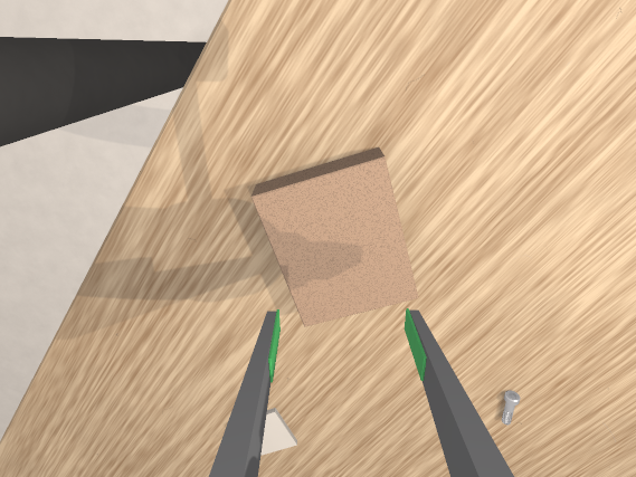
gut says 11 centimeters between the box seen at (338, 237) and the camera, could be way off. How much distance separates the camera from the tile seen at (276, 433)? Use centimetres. about 37 centimeters
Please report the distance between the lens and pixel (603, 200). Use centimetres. about 27 centimeters
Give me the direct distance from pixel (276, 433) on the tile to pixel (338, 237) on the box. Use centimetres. about 22.6 centimeters
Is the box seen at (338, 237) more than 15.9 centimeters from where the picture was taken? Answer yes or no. yes
